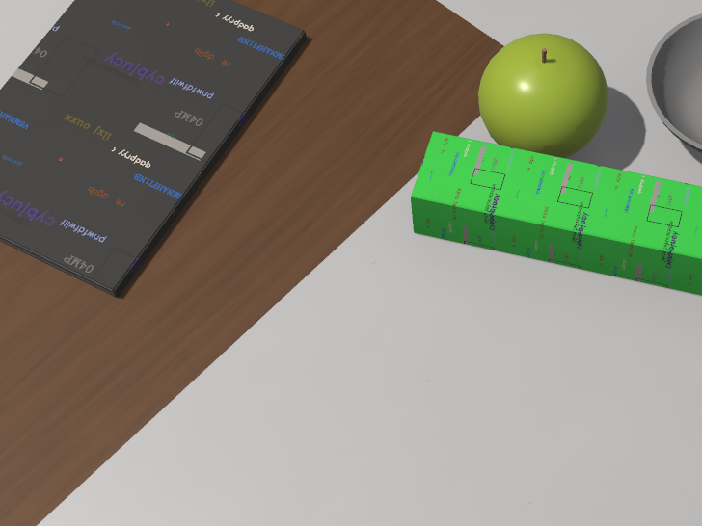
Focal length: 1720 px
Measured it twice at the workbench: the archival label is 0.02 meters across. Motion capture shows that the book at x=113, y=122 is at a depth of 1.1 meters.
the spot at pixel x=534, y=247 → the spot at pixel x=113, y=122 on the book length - 0.28 meters.
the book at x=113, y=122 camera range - 1.1 meters.
